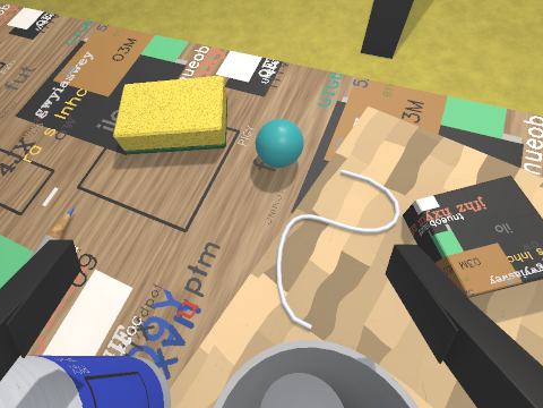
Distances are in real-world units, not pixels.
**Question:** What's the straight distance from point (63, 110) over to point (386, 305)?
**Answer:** 383 mm

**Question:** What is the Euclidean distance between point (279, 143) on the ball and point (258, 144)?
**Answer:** 21 mm

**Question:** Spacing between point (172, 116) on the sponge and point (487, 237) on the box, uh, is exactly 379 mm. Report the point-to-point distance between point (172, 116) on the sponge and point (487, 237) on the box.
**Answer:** 379 mm

